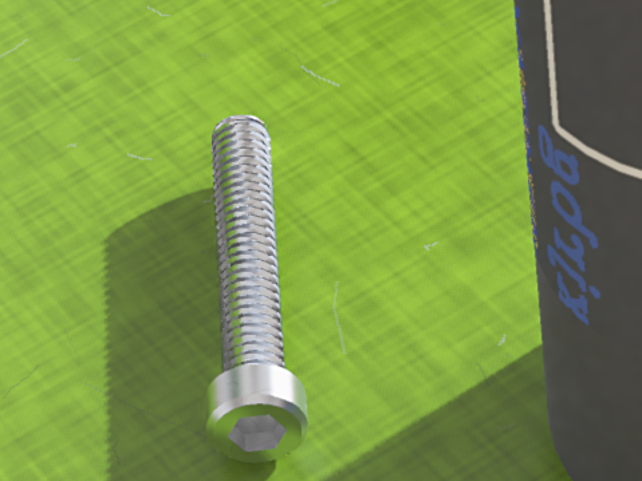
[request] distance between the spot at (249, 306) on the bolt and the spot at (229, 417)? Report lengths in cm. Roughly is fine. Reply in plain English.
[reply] The 3D distance between the spot at (249, 306) on the bolt and the spot at (229, 417) comes to 2 cm.
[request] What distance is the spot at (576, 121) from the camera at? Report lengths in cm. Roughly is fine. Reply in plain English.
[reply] In camera coordinates, the spot at (576, 121) has a depth of 40 cm.
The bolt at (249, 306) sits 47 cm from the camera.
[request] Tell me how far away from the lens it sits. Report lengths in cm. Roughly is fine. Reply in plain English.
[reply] In camera coordinates, the bolt at (249, 306) has a depth of 47 cm.
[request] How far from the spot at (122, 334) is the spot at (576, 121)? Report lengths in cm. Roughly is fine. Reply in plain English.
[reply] The direct distance between the spot at (576, 121) and the spot at (122, 334) works out to 12 cm.
